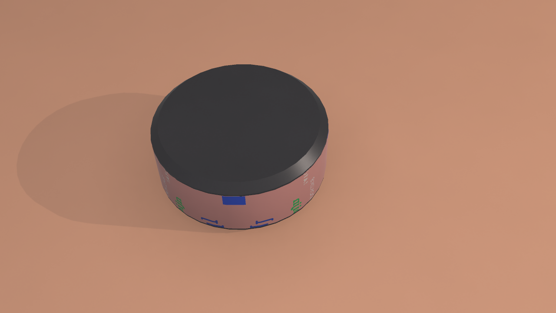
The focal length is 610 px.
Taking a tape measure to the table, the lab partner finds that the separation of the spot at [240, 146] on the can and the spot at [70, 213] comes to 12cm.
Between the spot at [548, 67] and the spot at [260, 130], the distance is 24.6cm.
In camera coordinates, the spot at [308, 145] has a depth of 36.1cm.
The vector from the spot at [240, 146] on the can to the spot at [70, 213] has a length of 12cm.
